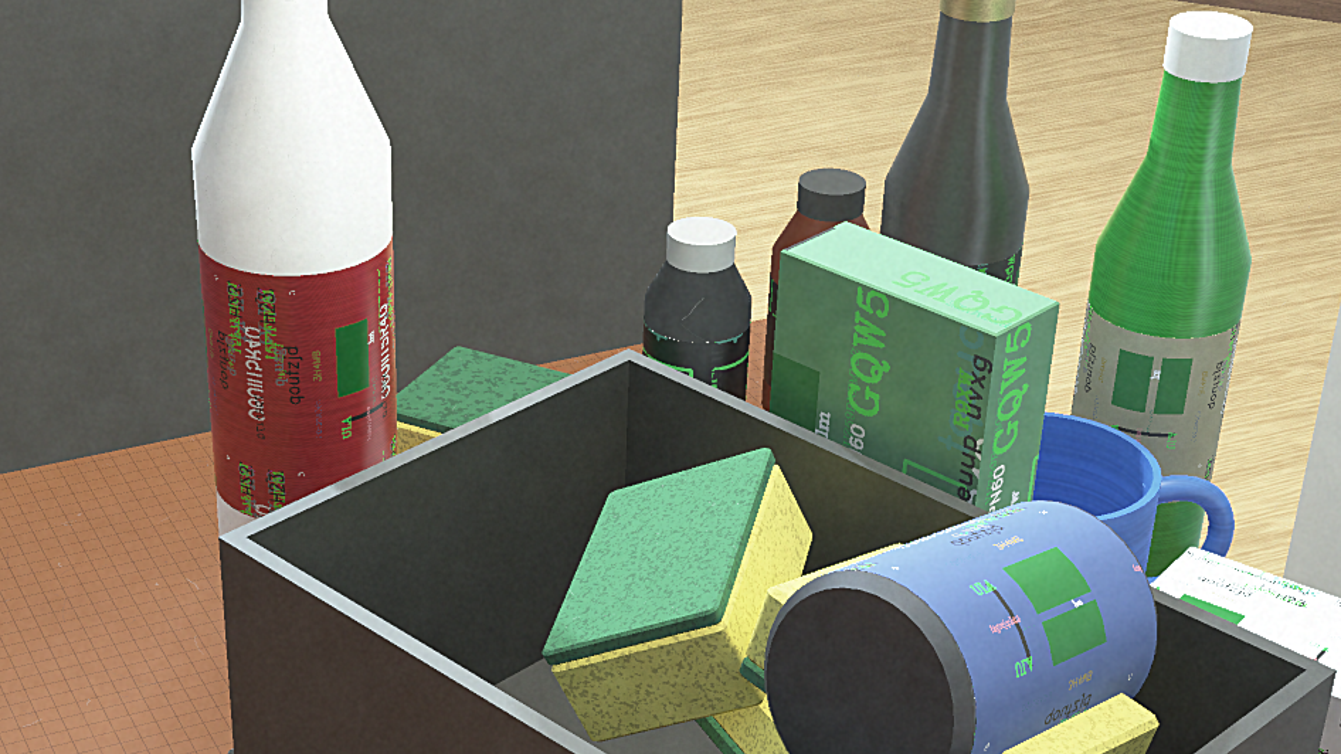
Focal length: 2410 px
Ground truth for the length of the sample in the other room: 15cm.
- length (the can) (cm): 12.5
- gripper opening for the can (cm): 6.6
